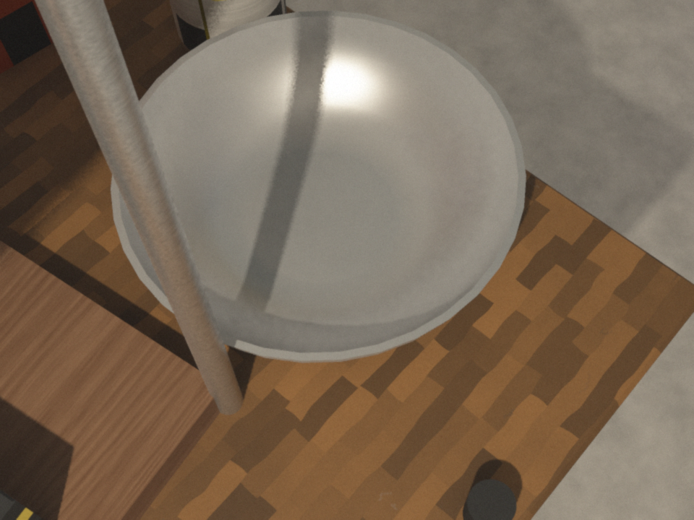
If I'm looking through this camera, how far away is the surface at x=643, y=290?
377 millimeters.
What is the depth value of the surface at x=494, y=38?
1475 millimeters.
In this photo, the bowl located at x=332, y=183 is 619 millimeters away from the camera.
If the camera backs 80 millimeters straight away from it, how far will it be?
699 millimeters.
